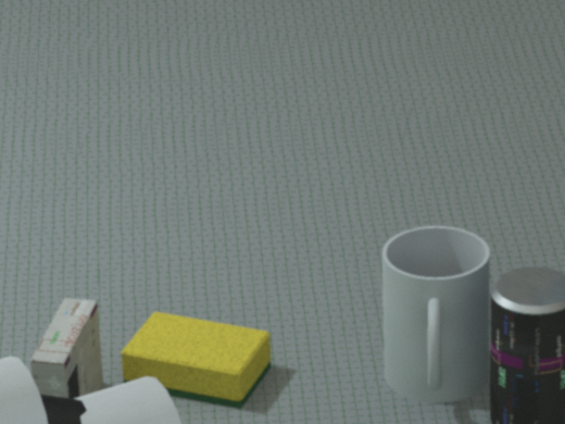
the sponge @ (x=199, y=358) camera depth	2.1 meters
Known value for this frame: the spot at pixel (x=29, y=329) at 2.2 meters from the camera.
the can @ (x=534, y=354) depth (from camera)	2 meters
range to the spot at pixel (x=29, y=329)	2.2 meters
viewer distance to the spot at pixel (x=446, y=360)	2.1 meters
